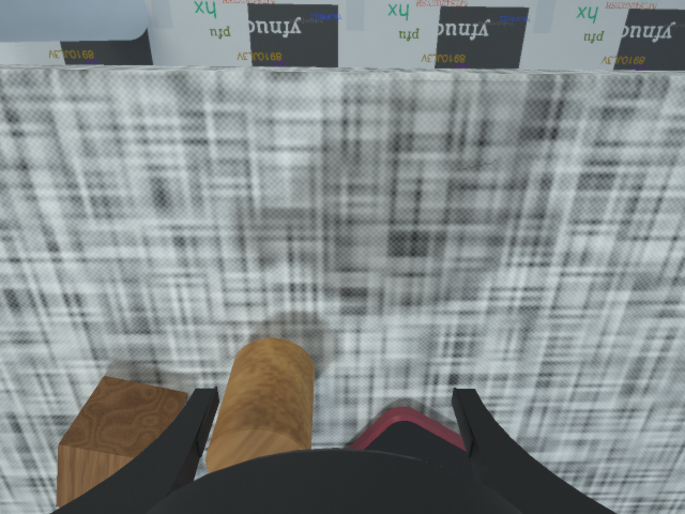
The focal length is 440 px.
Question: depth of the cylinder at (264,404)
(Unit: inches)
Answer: Approximately 6.1 inches.

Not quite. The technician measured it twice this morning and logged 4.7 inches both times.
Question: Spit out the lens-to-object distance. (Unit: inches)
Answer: 4.7 inches.

